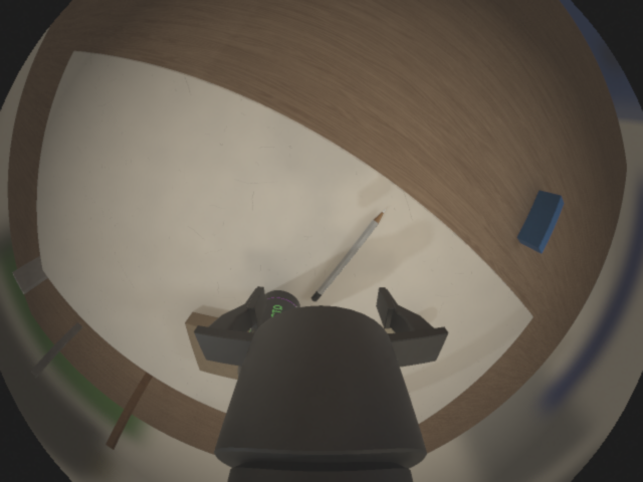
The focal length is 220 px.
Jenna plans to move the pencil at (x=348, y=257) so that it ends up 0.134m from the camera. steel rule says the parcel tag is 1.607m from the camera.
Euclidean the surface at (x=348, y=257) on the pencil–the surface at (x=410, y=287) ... 0.092m
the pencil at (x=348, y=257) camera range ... 0.213m
